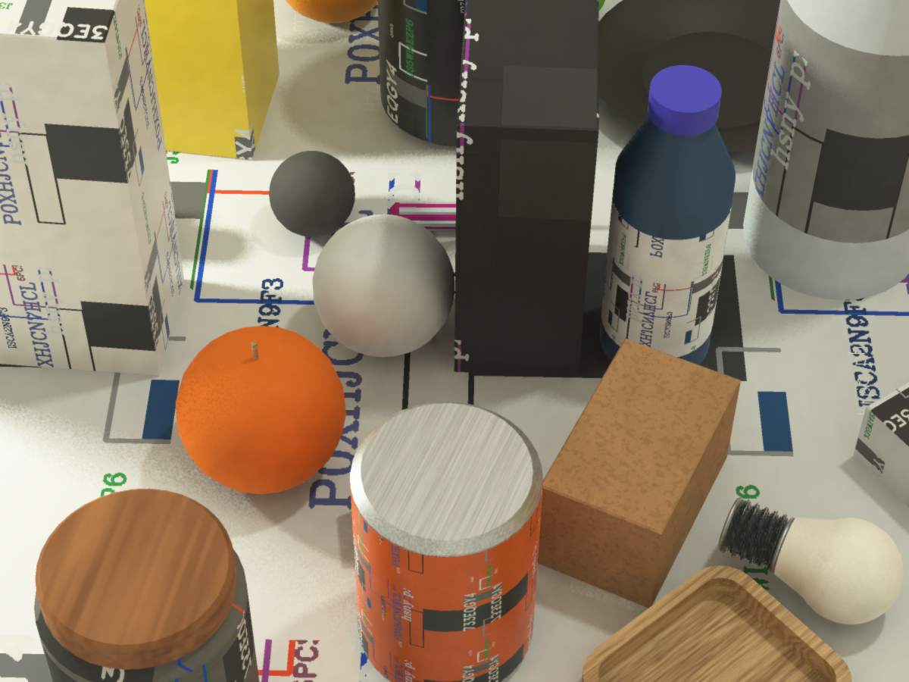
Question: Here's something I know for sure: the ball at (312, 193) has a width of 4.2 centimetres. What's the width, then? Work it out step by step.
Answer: True size ≈ 4.2 cm, as given
There's nothing to calculate: the width is 4.2 cm.
